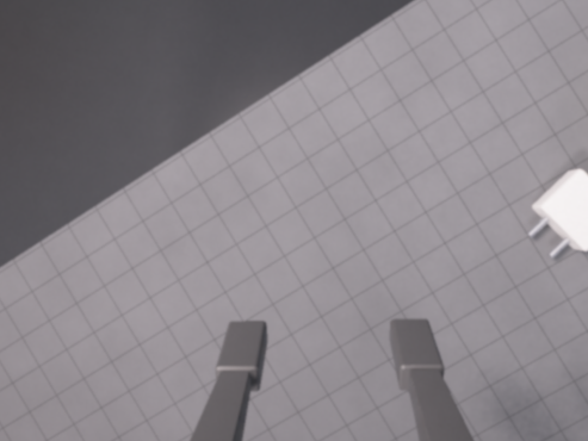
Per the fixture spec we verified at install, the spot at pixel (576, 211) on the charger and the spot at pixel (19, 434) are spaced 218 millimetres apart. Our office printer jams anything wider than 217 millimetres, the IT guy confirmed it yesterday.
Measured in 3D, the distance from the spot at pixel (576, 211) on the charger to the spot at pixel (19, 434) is 218 millimetres.
